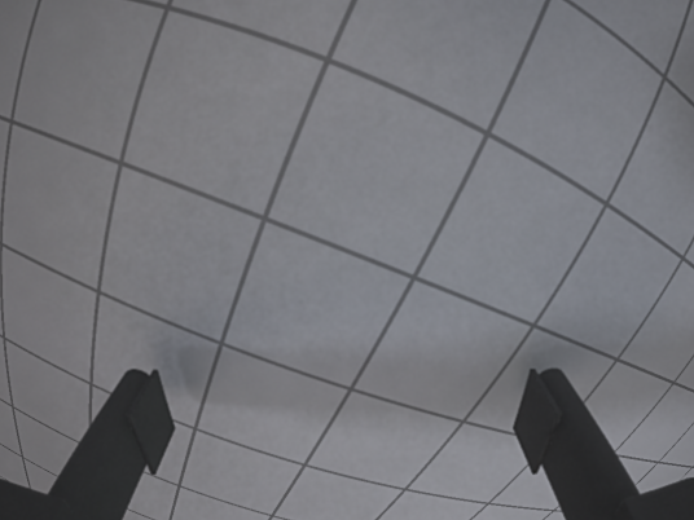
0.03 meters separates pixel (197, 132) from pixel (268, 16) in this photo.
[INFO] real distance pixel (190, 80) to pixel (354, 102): 0.04 meters
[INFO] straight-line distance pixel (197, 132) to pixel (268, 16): 0.03 meters
